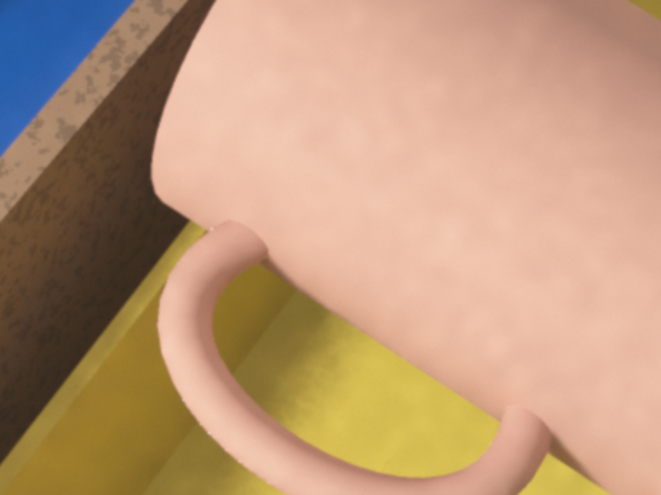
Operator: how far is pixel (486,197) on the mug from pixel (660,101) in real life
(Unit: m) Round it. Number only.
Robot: 0.04
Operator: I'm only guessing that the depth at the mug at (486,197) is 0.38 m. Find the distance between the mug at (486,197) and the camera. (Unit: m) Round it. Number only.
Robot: 0.39
